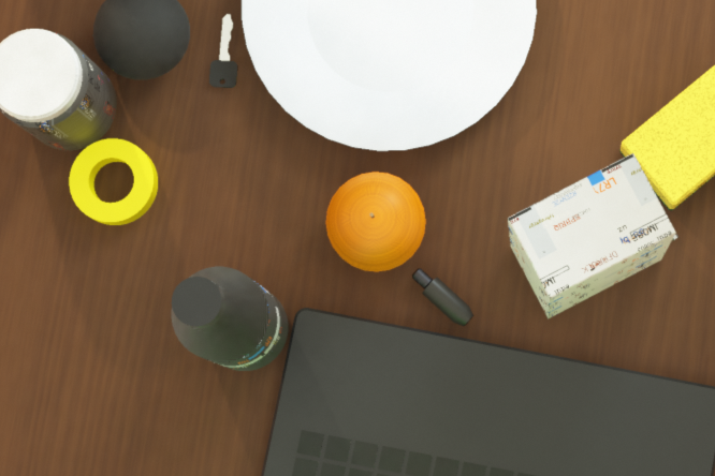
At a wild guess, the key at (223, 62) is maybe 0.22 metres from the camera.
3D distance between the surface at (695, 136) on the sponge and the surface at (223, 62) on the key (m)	0.34
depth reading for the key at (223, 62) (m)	1.61
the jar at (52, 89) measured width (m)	0.06
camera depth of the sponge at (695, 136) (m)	1.57
